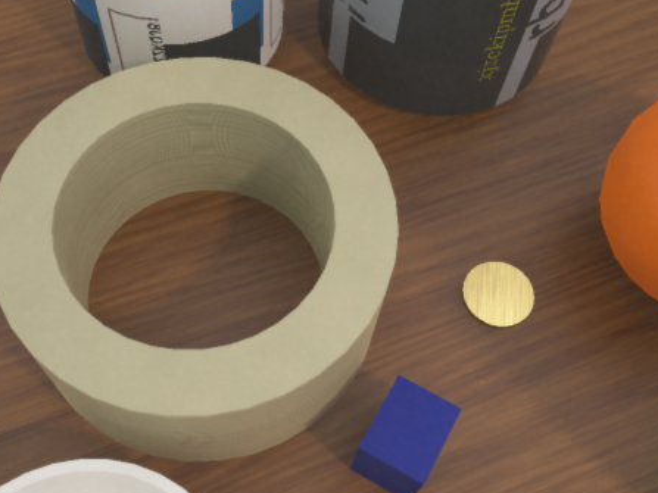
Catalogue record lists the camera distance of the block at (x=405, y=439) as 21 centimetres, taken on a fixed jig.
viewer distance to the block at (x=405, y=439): 21 centimetres.
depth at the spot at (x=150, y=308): 24.9 centimetres.
